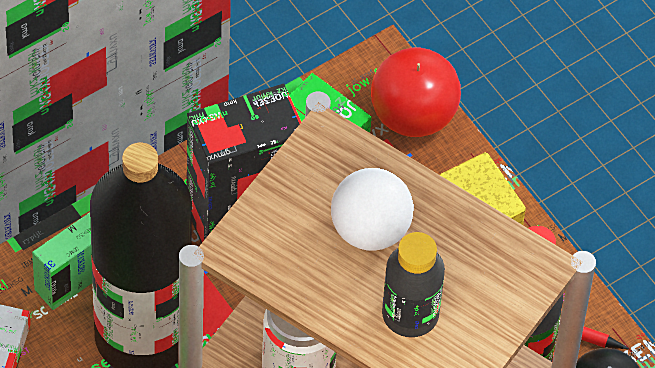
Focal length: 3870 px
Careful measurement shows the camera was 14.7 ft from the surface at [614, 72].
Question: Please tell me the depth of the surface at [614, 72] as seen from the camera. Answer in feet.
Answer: 14.7 ft

